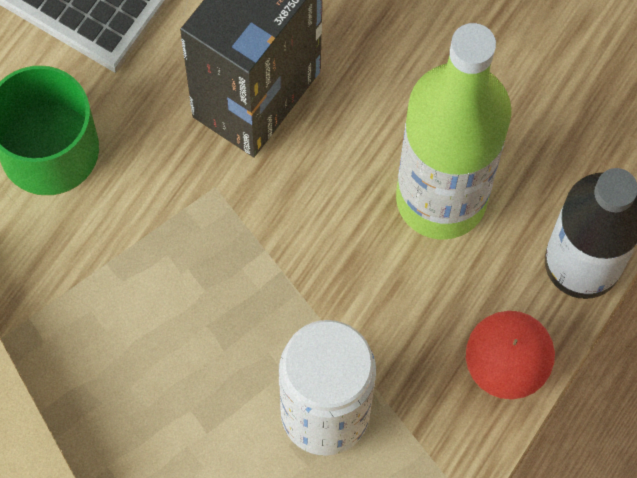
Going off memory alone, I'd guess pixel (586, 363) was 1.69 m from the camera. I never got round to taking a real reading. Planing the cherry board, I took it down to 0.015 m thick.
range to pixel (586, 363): 2.24 m
